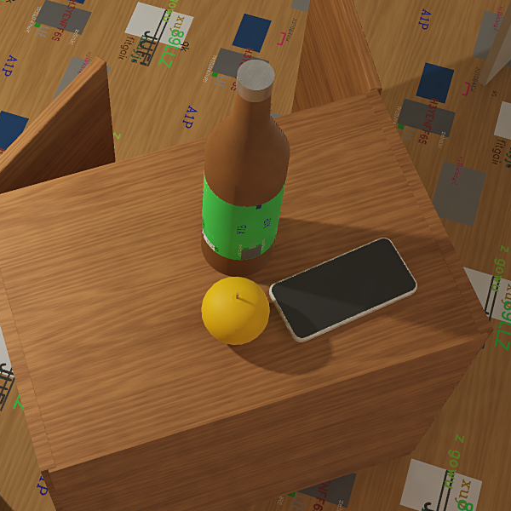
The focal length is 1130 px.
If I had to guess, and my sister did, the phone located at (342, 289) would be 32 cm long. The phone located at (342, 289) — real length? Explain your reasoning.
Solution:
Depth ≈ 114.2 cm
Opposite edges: (281, 316), (403, 262)
Apparent span = √((403 − 281)² + (316 − 262)²) = 133 px
True span = depth × apparent span / focal length = 114.2 × 133 / 1130 = 13.4 cm
